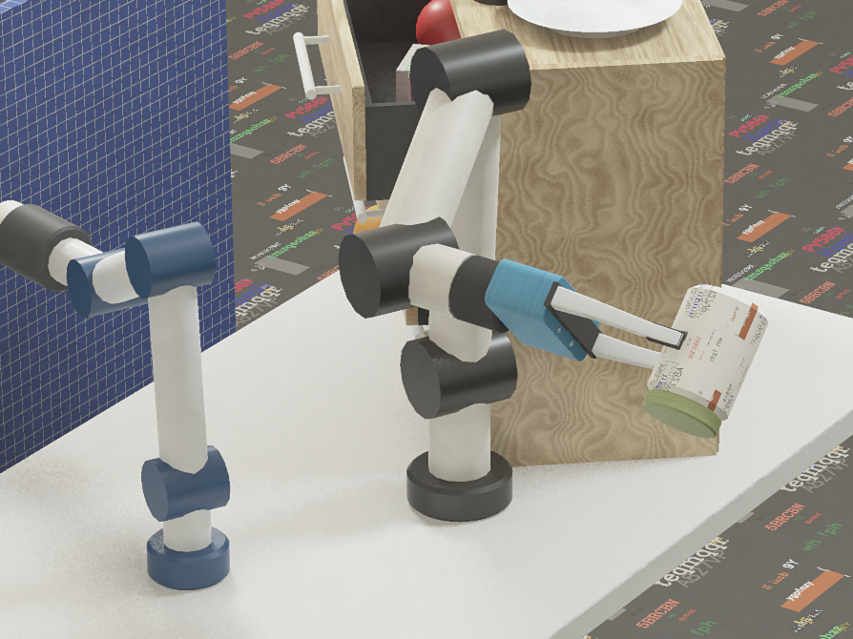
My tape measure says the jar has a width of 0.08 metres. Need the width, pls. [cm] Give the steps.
True span ≈ 8.0 cm (as stated)
No estimate is needed, so the answer is 8.0 cm.
